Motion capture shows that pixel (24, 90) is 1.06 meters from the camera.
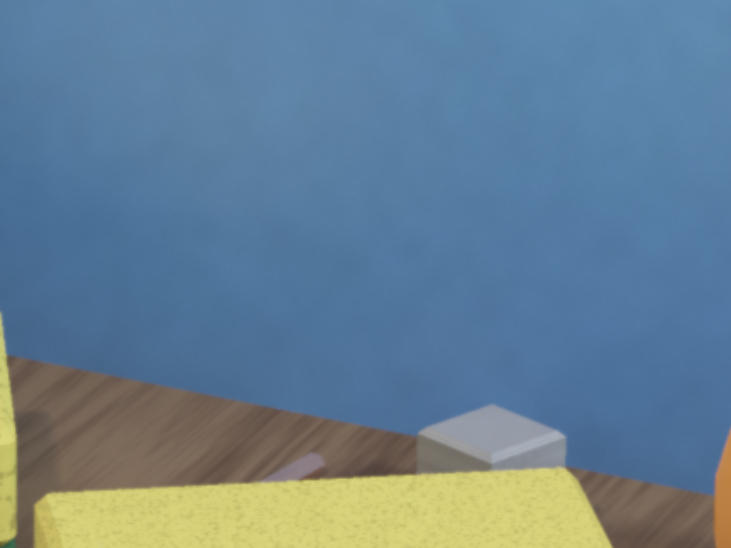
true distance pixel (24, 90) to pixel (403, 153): 0.06 meters
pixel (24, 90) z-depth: 1.06 meters
